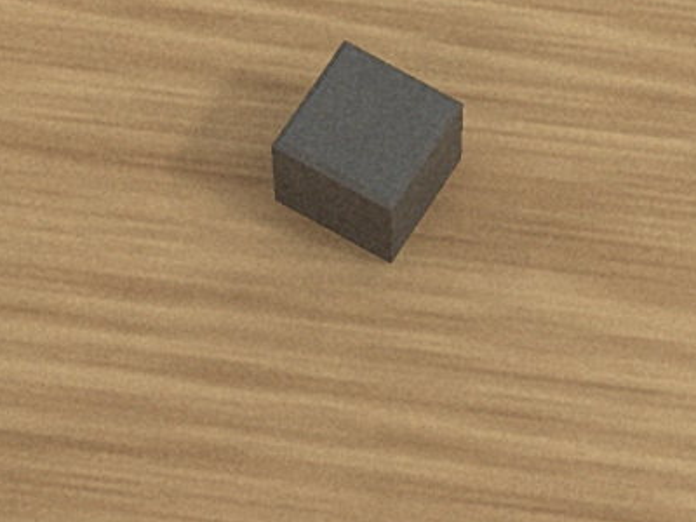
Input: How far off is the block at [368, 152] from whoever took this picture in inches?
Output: 28.3 in
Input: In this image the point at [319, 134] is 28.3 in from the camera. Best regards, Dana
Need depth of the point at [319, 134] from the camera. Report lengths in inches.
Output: 28.3 in
